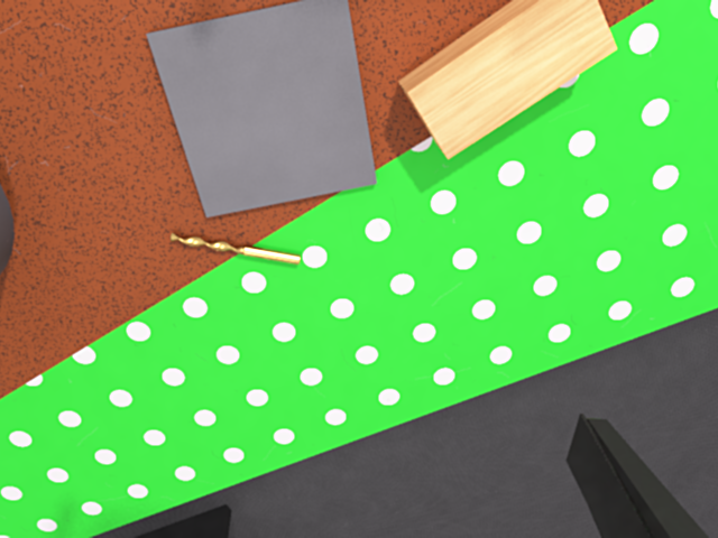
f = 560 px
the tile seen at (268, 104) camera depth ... 22.9 centimeters.
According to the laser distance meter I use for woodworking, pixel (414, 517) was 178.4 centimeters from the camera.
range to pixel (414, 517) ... 178.4 centimeters.
